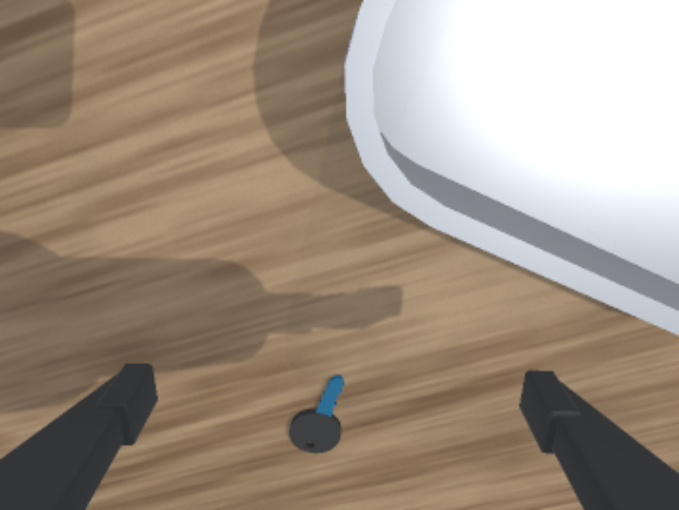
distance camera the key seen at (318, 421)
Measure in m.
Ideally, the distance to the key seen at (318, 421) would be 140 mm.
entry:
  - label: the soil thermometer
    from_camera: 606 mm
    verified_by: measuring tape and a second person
0.199
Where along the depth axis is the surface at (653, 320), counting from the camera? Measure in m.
0.125
